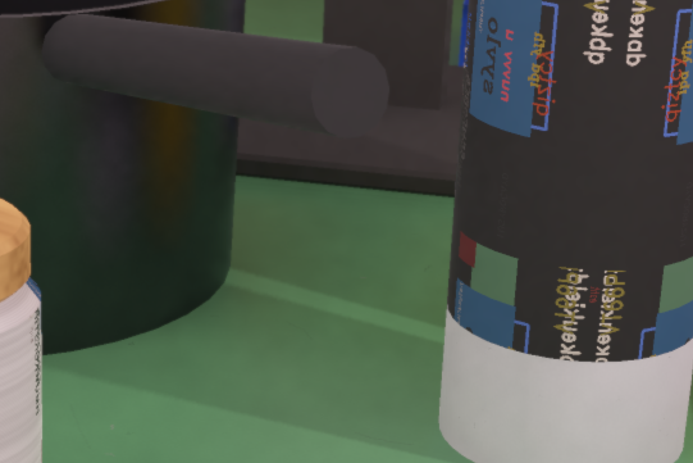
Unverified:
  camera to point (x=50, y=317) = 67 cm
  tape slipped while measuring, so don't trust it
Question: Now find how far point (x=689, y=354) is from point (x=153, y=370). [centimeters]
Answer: Roughly 17.4 centimetres.

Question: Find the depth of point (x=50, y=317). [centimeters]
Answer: Roughly 66 centimetres.

